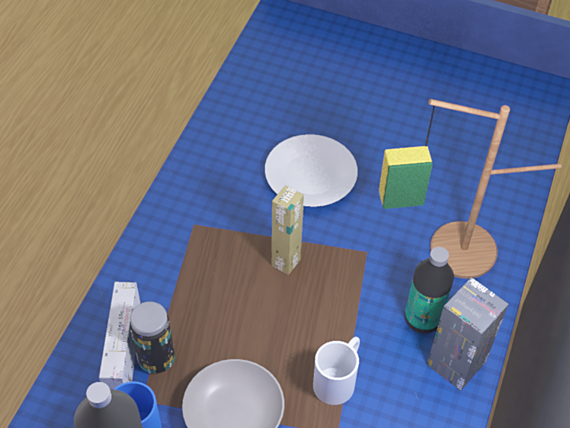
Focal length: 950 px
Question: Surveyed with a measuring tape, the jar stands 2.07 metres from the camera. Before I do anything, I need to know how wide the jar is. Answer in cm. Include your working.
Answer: Distance from the camera = 207.0 cm (as stated)
Opposite edges: (133, 341), (171, 333)
Size in the image = sqrt((171 - 133)^2 + (341 - 333)^2) = 39 px
Real size = distance from the camera * size in the image / focal length = 207.0 * 39 / 950 = 8.5 cm
